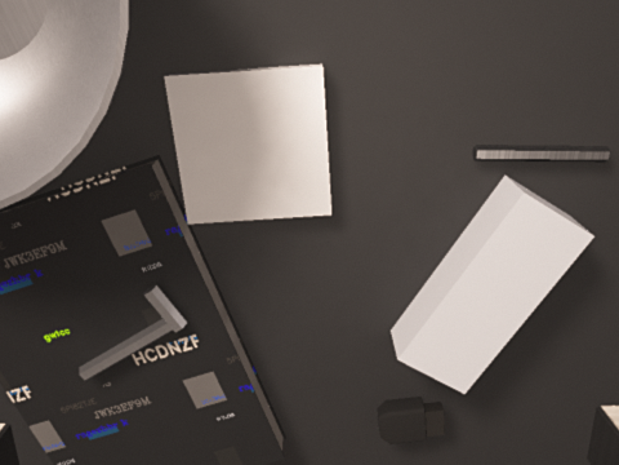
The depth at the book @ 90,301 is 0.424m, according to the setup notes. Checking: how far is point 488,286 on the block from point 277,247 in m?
0.154
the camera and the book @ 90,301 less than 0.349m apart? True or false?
false
